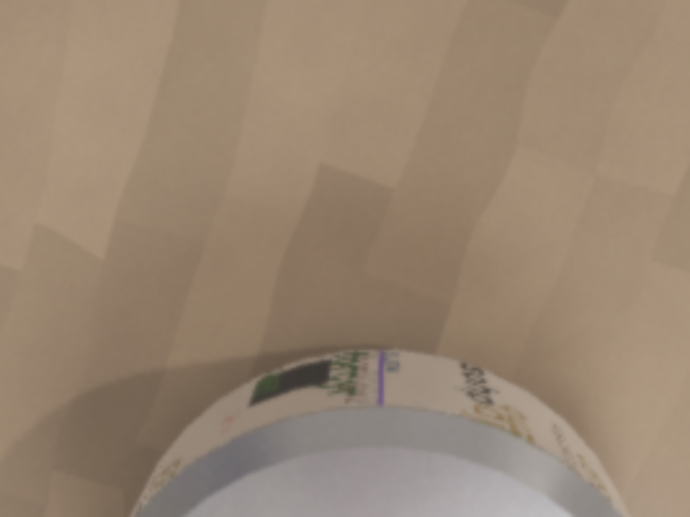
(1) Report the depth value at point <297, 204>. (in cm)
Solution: 16.6
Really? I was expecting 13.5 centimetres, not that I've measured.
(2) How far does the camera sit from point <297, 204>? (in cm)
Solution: 16.6
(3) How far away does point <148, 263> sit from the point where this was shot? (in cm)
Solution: 16.8
